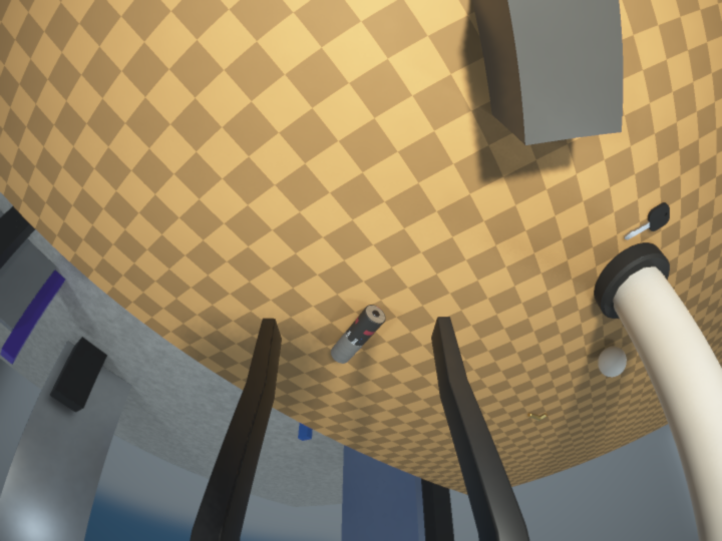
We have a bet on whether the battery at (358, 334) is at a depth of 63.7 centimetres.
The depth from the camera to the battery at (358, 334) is 30.5 centimetres.
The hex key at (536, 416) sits 48.1 centimetres from the camera.
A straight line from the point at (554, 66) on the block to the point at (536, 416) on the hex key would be 52.2 centimetres long.
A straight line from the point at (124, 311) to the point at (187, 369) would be 58.6 centimetres long.
